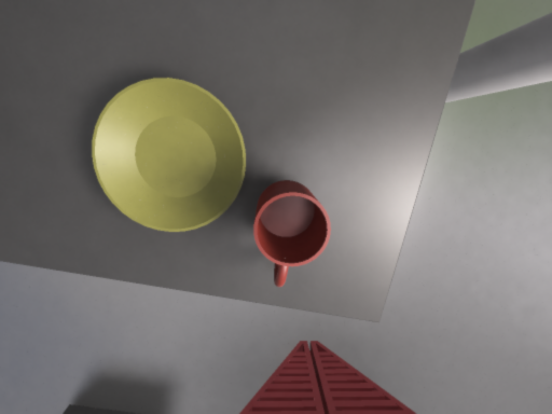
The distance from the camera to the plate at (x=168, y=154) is 33cm.
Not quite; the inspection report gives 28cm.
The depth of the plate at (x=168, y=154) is 28cm.
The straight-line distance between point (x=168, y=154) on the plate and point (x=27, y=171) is 13cm.
